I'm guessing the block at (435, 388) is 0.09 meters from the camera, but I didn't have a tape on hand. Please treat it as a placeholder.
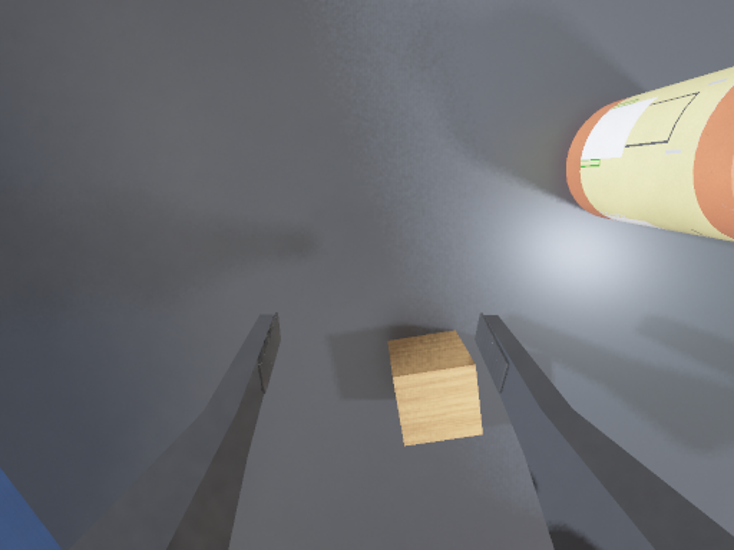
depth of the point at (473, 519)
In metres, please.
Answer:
0.288 meters
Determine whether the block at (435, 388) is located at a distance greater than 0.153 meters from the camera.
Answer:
Yes
